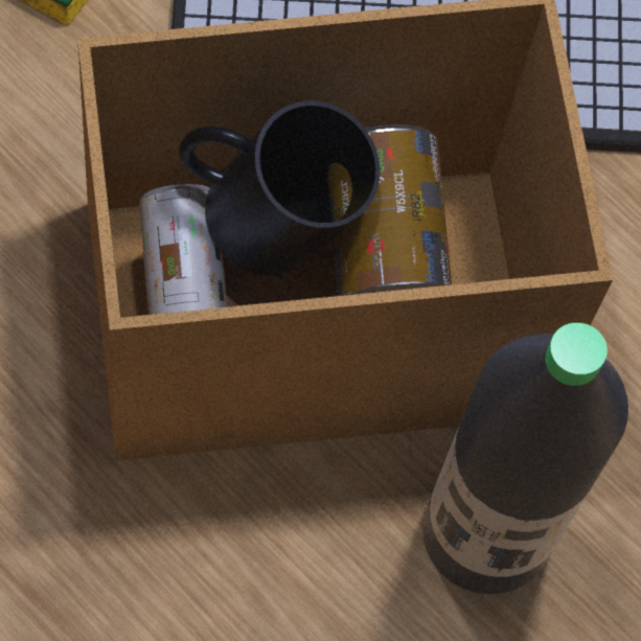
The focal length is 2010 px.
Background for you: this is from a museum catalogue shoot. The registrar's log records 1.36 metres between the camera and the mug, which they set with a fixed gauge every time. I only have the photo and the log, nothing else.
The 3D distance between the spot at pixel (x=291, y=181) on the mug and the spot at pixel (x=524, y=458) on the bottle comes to 0.31 metres.
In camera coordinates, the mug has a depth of 1.36 metres.
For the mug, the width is 0.09 metres.
